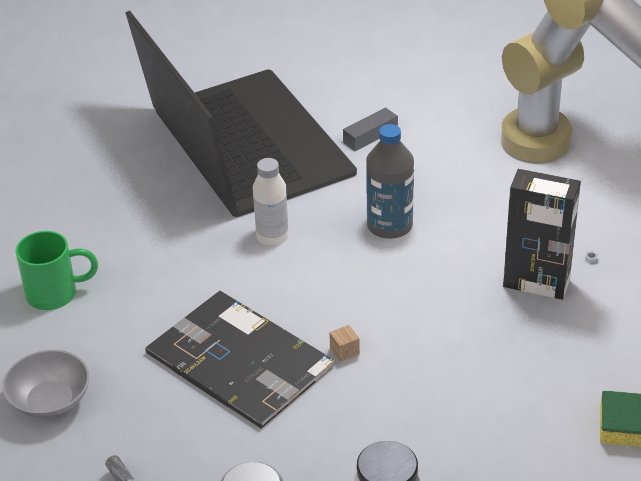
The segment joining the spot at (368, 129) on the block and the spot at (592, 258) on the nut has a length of 1.4 ft.
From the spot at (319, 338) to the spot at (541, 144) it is 1.7 ft.
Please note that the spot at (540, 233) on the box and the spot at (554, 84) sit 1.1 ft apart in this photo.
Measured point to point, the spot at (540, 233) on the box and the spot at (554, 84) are 1.1 ft apart.
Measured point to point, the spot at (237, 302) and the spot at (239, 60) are 2.1 ft apart.
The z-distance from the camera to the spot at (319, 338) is 7 ft.
